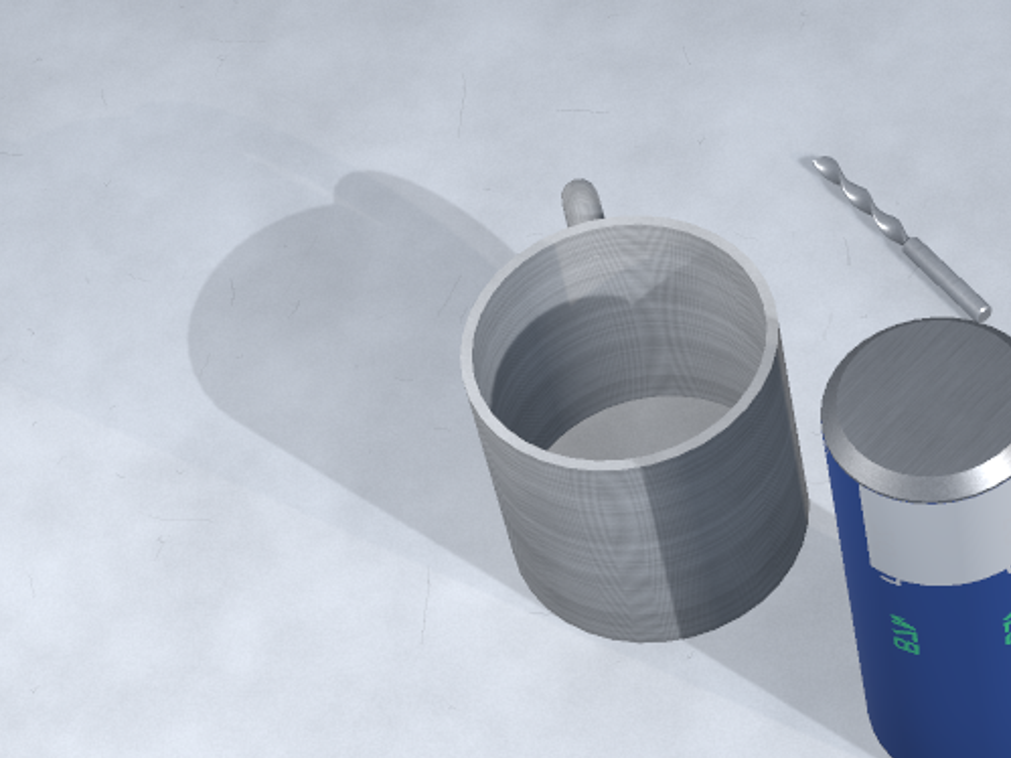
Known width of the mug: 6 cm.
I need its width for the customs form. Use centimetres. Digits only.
6
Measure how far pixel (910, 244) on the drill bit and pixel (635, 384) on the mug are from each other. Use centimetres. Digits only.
7
